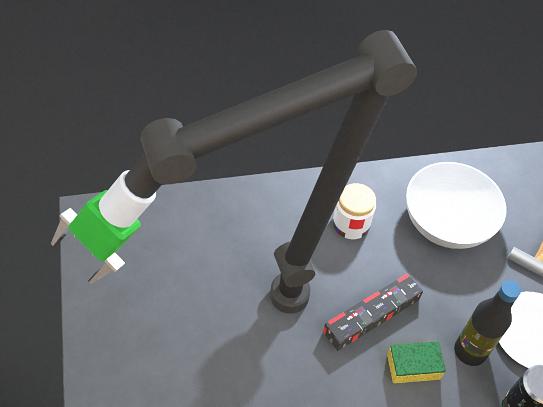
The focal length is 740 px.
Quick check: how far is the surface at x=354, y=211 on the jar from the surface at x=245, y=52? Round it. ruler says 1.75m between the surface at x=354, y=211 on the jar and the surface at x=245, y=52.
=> I get 1.75m.
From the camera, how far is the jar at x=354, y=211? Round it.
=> The camera is 1.37m from the jar at x=354, y=211.
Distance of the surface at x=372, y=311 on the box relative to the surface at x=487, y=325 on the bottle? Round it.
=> I get 0.21m.
